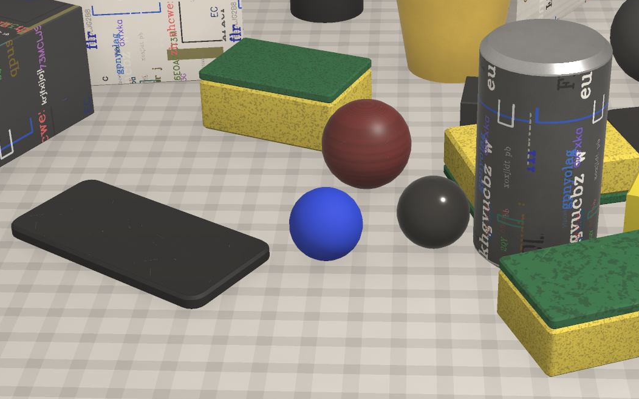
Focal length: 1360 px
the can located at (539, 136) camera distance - 672 millimetres
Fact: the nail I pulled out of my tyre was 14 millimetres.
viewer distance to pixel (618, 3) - 1052 millimetres
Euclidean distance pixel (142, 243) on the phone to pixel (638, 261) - 264 millimetres
